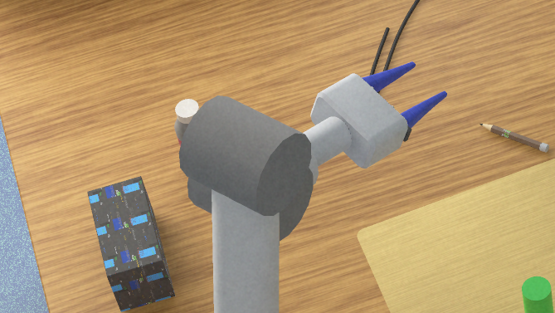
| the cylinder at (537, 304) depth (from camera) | 2.53 meters |
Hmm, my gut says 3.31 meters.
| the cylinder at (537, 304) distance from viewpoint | 2.53 meters |
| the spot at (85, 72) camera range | 2.95 meters |
